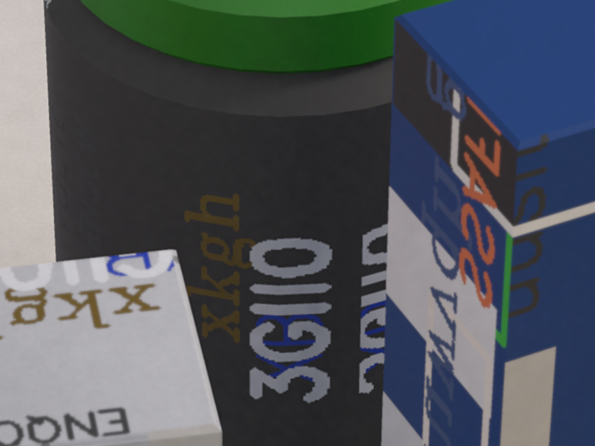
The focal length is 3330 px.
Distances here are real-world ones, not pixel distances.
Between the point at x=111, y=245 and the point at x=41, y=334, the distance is 7 in.
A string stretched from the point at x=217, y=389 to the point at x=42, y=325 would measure 7 in.
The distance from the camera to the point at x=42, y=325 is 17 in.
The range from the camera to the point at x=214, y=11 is 22 in.
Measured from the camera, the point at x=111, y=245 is 24 in away.
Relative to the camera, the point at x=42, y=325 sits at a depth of 17 in.
